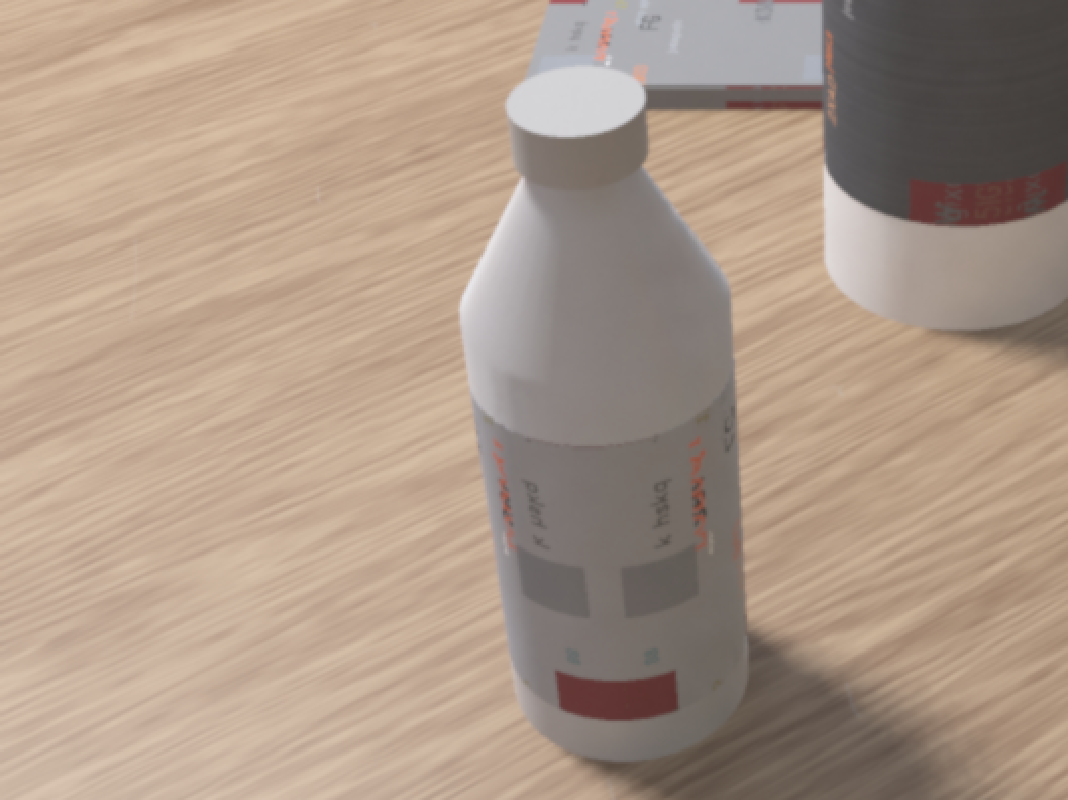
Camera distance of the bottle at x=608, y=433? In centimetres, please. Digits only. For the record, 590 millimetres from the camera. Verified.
59
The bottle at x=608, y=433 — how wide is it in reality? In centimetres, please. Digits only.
8
